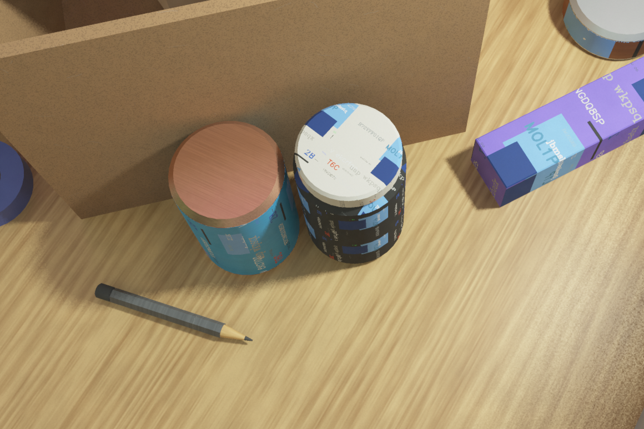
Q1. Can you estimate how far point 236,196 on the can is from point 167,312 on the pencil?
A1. 5 inches

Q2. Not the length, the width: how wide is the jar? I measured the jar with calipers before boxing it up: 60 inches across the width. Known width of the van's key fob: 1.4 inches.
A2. Roughly 2.7 inches. The 60 inches figure must have the wrong number or unit.

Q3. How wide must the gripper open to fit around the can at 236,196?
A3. 2.7 inches

